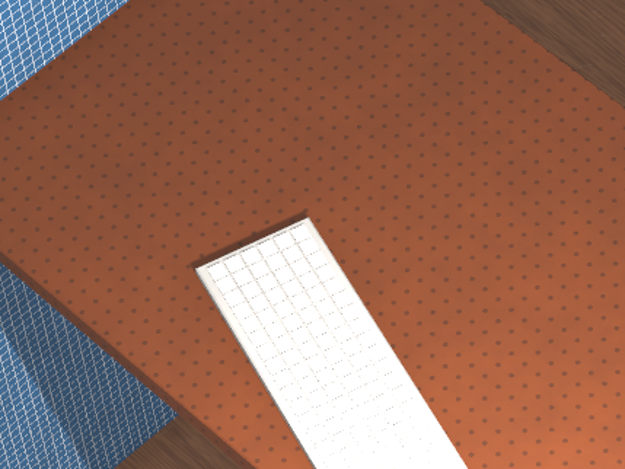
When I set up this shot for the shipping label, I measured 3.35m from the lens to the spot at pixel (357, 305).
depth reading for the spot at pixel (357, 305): 3.35m
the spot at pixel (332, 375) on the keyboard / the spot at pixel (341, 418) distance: 0.04m
